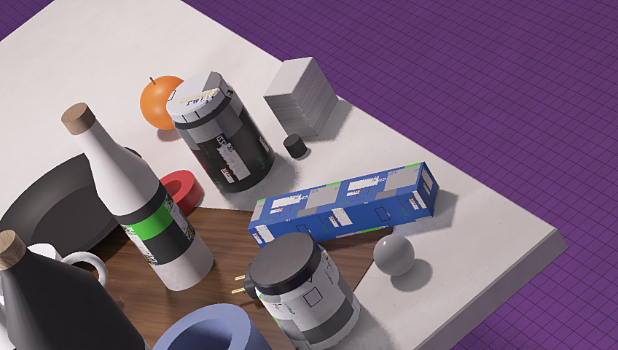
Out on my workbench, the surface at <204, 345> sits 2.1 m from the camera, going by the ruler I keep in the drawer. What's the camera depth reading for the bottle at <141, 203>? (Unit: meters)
2.18 m

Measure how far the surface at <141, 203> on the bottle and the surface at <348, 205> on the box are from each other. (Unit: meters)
0.29 m

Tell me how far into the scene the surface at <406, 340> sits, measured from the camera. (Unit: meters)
1.96 m

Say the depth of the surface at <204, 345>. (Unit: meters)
2.1 m

